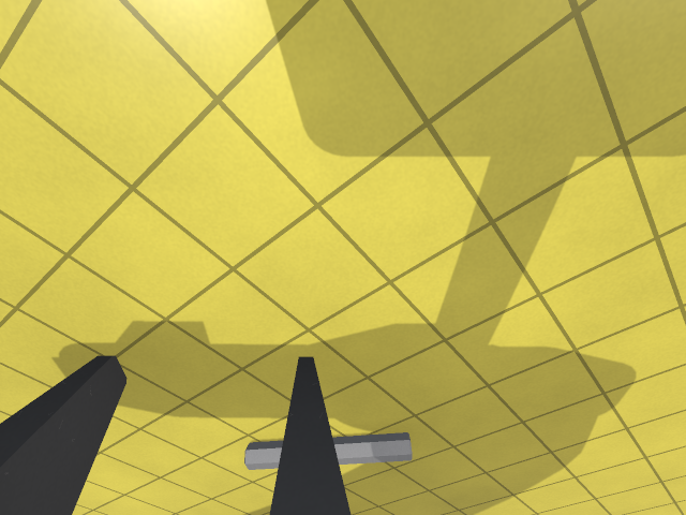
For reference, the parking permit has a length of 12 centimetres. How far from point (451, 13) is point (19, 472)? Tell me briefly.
approx 10.6 centimetres
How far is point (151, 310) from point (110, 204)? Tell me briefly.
Around 2.9 centimetres.
